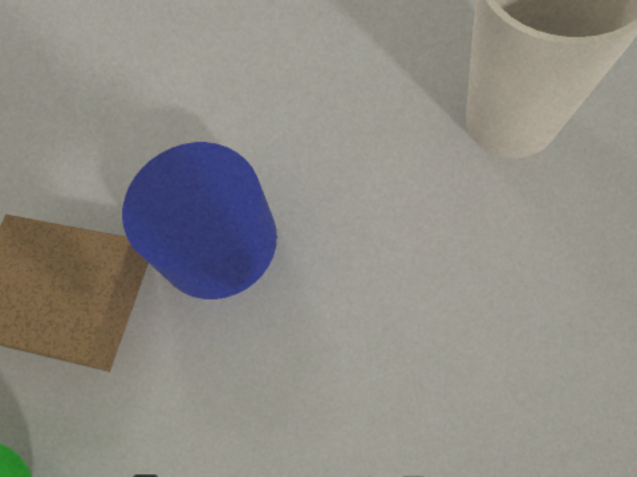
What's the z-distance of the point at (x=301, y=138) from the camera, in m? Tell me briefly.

The point at (x=301, y=138) has a depth from the camera of 0.298 m.

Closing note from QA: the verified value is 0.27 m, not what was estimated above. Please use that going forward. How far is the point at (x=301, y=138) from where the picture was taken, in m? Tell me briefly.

The z-distance from the camera to the point at (x=301, y=138) is 0.27 m.

